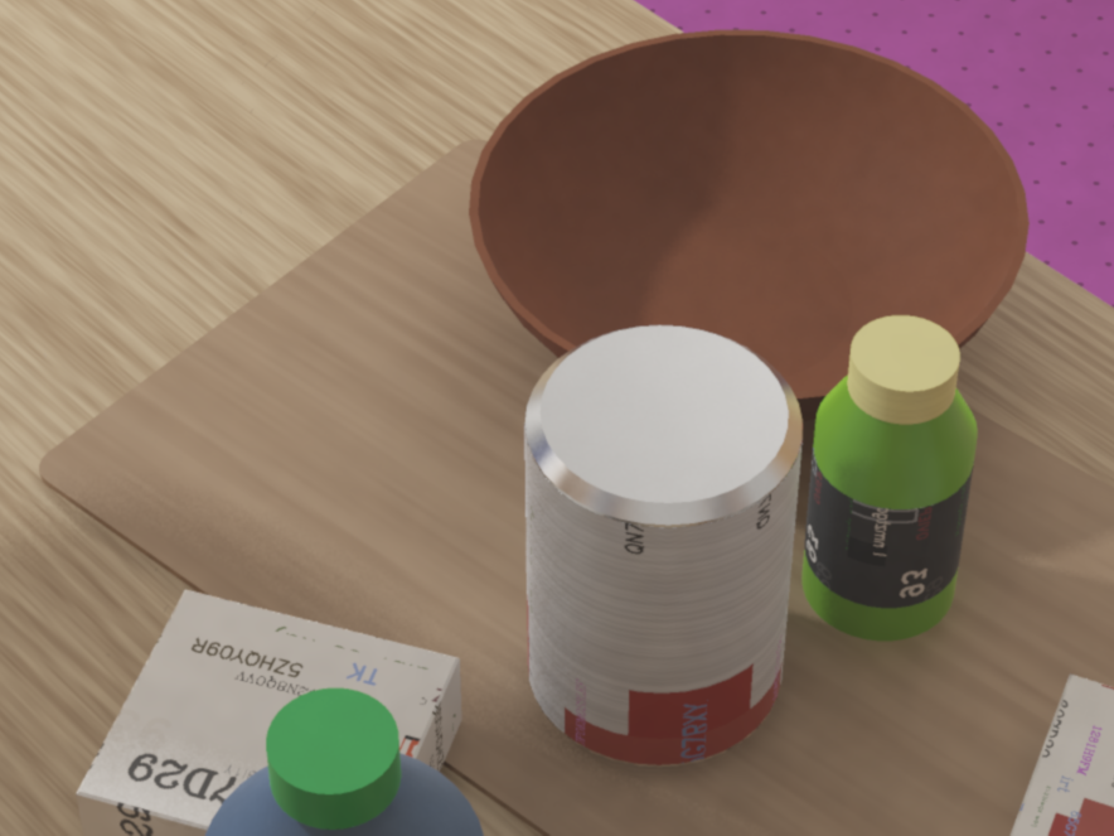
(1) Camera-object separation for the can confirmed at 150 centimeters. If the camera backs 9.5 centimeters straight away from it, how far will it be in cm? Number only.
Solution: 159.5
